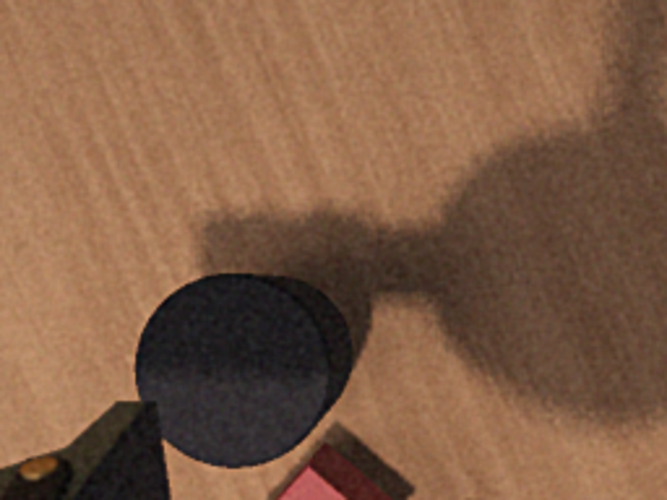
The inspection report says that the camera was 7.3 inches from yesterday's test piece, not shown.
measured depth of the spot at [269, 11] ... 10.5 inches
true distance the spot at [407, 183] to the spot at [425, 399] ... 3 inches
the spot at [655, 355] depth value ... 9.6 inches
